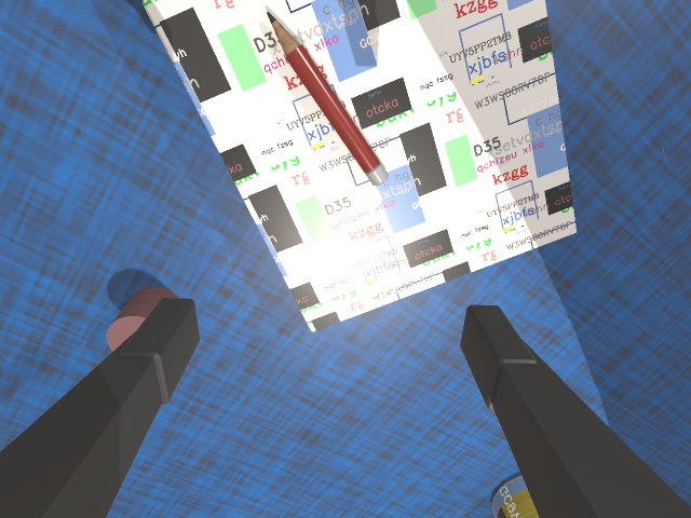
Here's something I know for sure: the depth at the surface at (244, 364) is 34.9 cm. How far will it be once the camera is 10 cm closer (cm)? 24.9 cm
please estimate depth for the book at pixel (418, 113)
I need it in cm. 24.4 cm
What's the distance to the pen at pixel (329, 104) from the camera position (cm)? 22.6 cm
